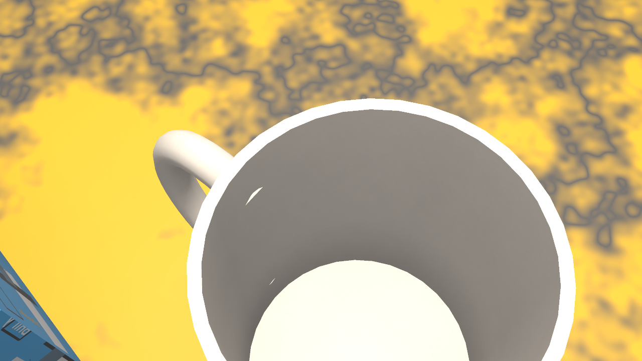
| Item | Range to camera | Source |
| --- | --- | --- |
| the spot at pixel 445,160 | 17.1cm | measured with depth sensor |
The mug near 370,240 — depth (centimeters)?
23
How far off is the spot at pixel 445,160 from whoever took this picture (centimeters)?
17.1
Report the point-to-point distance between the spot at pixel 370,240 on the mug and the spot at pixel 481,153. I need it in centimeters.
7.9
